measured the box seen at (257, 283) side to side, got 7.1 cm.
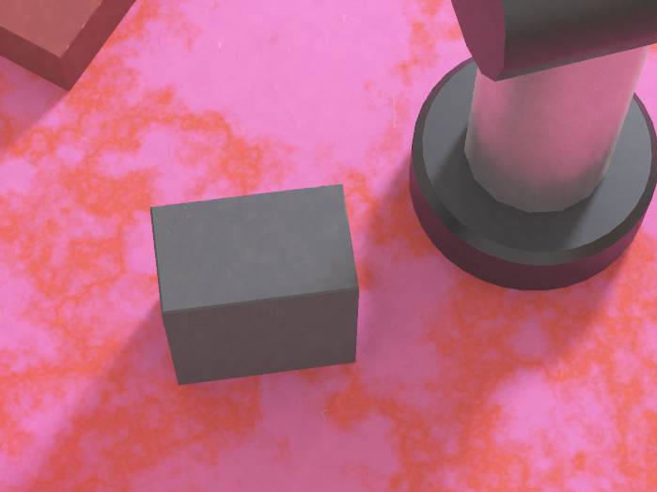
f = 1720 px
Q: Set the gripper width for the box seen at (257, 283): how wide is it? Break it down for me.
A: True span: about 7.1 cm (as stated)
No estimate is needed, so the answer is 7.1 cm.
